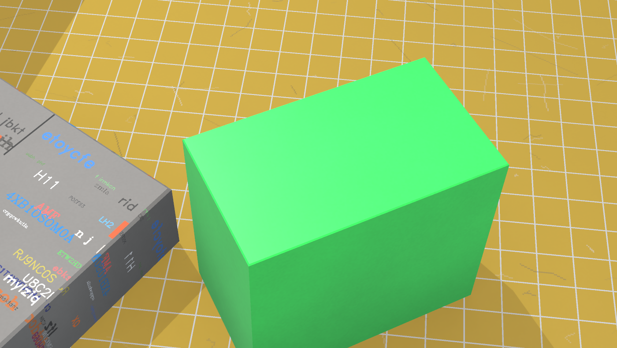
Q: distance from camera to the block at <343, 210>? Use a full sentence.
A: Along the camera's viewing axis, the block at <343, 210> is 22cm out.
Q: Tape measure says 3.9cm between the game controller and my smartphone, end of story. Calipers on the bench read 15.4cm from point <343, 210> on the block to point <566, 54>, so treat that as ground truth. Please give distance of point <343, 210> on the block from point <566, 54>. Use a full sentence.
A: Point <343, 210> on the block and point <566, 54> are 15.4cm apart.
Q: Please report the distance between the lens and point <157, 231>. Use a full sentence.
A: Along the camera's viewing axis, point <157, 231> is 26.5cm out.
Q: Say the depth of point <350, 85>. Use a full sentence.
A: Point <350, 85> is at a depth of 23.9cm.
